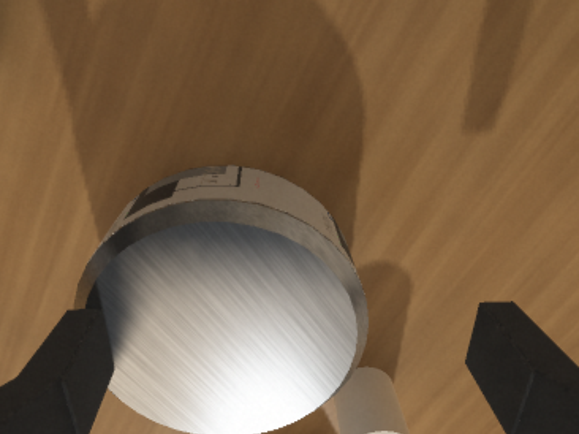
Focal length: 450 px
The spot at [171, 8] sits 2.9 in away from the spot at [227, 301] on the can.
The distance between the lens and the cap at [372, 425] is 5.6 in.
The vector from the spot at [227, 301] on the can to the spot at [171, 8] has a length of 2.9 in.
